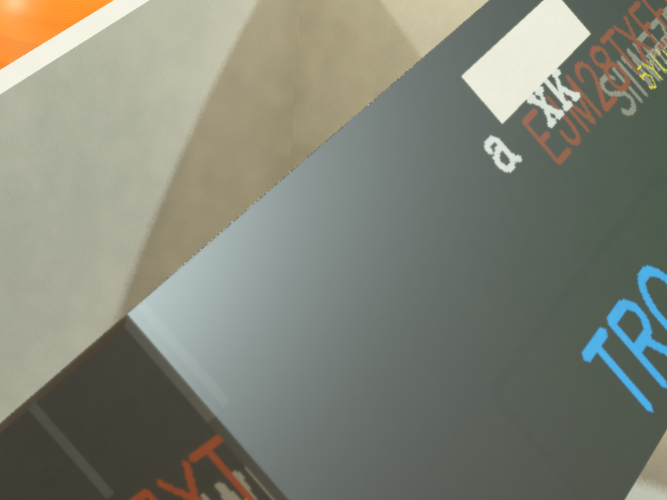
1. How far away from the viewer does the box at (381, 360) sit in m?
0.219 meters.
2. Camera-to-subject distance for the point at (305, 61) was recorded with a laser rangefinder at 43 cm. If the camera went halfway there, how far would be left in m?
0.215 meters.
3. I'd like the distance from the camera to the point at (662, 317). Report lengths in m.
0.262 meters.
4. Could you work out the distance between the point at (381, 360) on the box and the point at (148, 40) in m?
0.159 meters.
